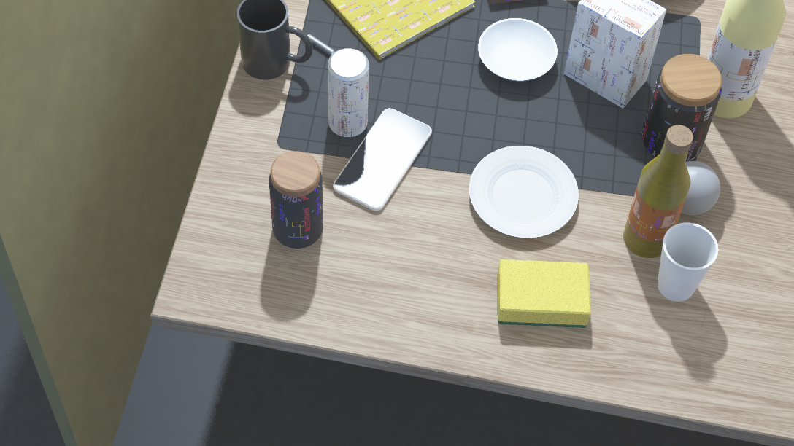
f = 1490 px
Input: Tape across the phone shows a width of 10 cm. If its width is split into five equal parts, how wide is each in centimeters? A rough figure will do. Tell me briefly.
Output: That would be 2 cm.
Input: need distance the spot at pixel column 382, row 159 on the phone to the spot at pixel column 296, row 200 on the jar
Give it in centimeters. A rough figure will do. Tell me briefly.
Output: Straight line: 27 cm.
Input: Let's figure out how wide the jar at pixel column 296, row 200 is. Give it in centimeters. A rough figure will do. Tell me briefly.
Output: 9 cm
